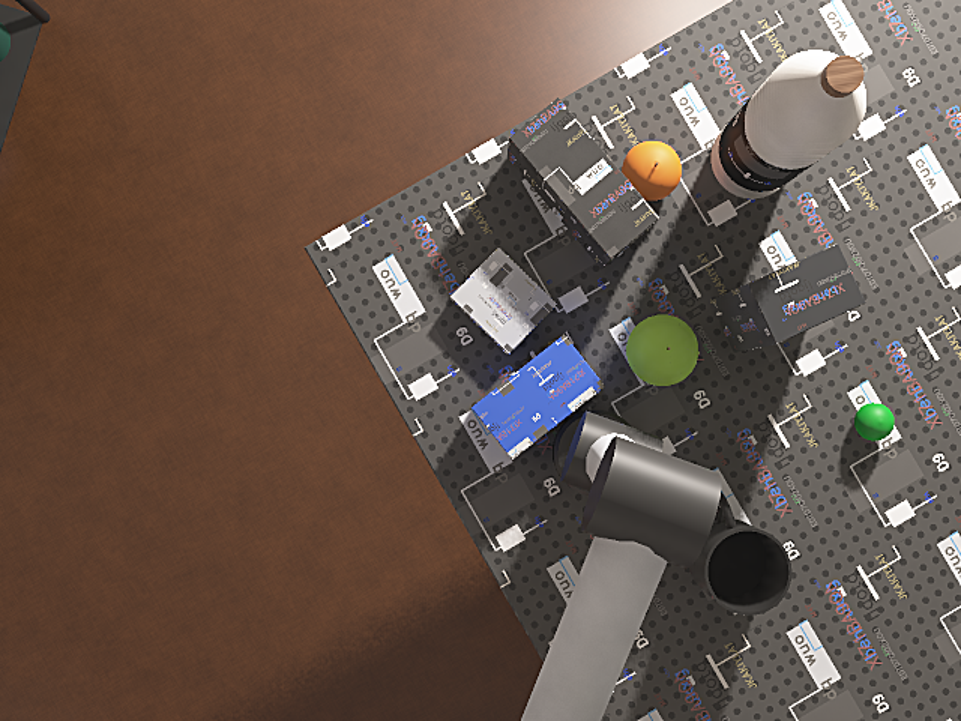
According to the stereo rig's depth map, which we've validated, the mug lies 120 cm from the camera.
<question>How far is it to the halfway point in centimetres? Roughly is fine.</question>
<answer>60</answer>
